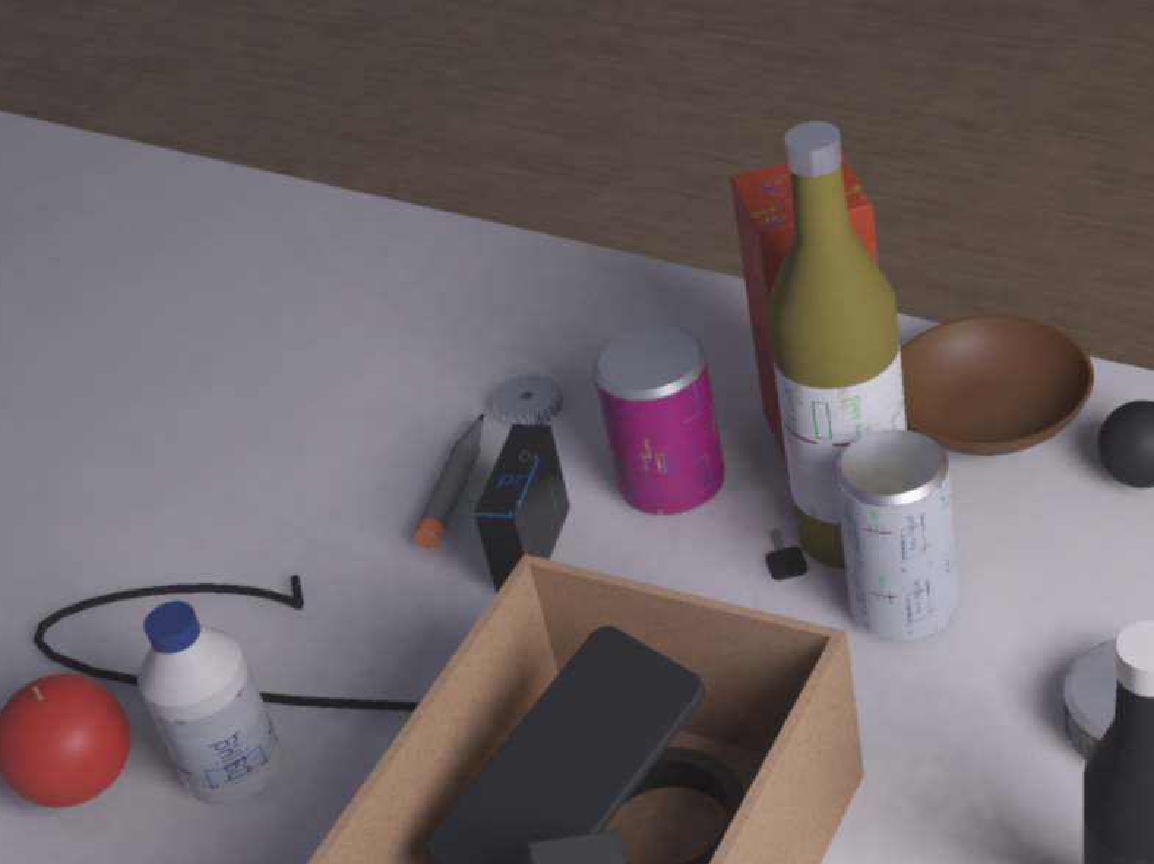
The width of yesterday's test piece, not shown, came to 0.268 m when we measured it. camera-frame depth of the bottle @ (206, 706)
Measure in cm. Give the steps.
Real size ≈ 6.1 cm
Opposite edges: (155, 723), (253, 680)
Size in pixels = √((253 - 155)² + (723 - 680)²) = 107 px
Focal length ≈ 1980 px
Distance = focal length × real size / size in pixels = 1980 × 6.1 / 107 = 112.9 cm
